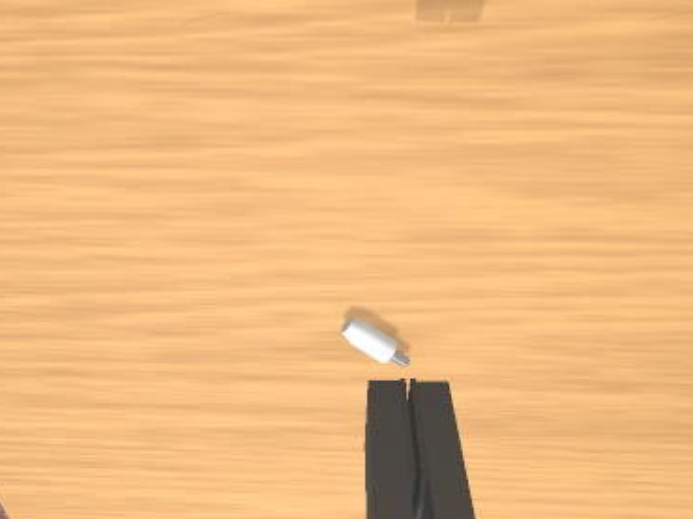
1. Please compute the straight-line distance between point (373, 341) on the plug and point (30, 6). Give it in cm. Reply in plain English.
Straight-line distance, point (373, 341) on the plug to point (30, 6): 17.7 centimetres.
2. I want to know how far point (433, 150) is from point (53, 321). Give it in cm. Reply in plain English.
The straight-line distance between point (433, 150) and point (53, 321) is 19 centimetres.
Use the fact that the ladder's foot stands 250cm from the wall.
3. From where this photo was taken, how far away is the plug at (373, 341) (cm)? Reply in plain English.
Relative to the camera, the plug at (373, 341) sits at a depth of 25.2 centimetres.
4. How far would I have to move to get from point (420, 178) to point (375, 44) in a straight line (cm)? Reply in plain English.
As the crow flies, point (420, 178) to point (375, 44) is 5.1 centimetres.
